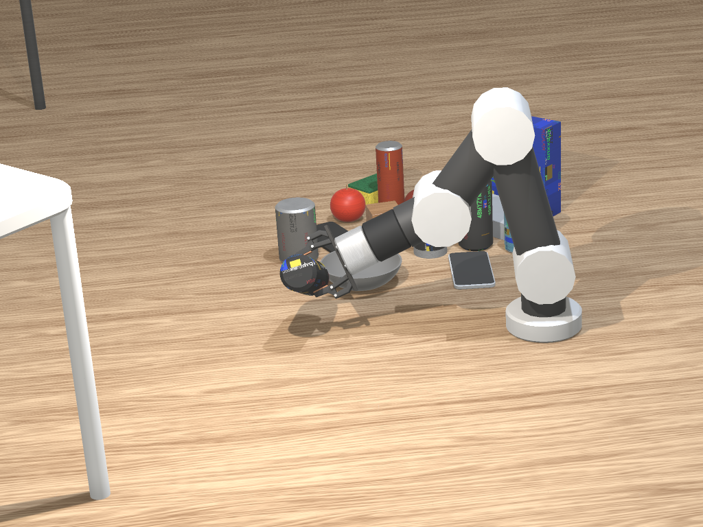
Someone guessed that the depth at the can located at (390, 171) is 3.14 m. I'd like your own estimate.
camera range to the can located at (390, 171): 2.99 m
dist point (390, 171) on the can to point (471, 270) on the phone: 0.37 m
